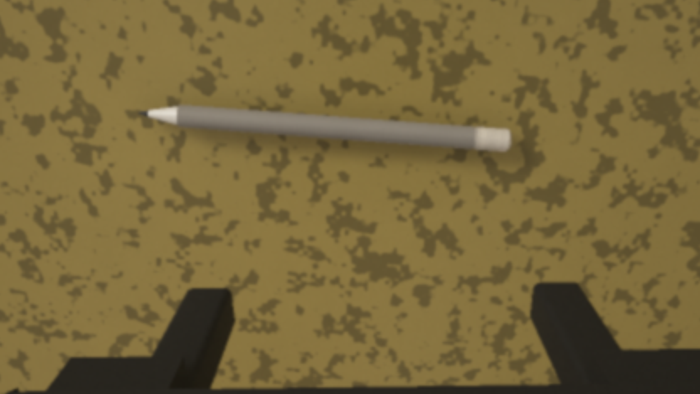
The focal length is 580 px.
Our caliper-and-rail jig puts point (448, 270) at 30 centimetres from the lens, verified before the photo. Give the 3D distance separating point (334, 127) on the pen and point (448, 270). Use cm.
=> 9.7 cm
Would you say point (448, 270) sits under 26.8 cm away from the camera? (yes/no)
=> no
